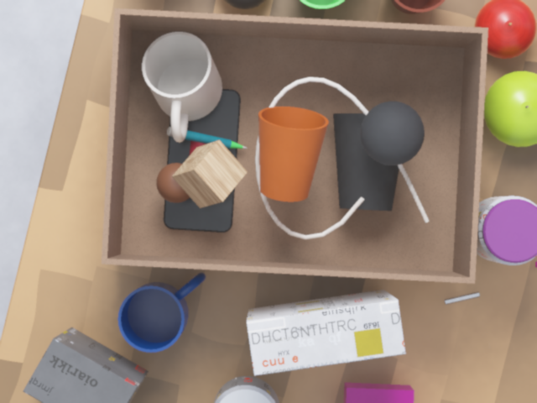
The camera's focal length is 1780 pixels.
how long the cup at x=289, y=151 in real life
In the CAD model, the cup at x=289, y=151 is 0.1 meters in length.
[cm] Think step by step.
True span ≈ 10.0 cm (your figure)
There's nothing to calculate: the length is 10.0 cm.
